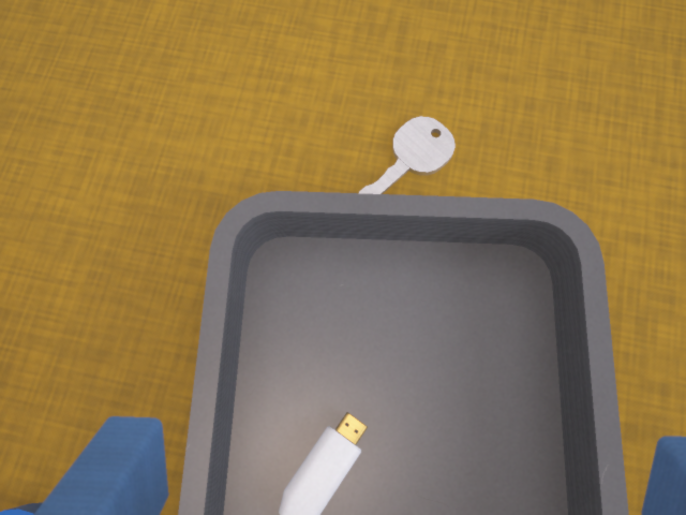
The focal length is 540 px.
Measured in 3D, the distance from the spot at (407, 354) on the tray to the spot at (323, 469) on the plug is 4.7 cm.
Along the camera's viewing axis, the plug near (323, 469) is 16.8 cm out.
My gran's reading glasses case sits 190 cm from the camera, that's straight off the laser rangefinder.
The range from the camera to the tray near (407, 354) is 18.6 cm.
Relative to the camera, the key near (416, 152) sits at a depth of 20.8 cm.
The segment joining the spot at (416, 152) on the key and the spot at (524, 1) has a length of 8.8 cm.
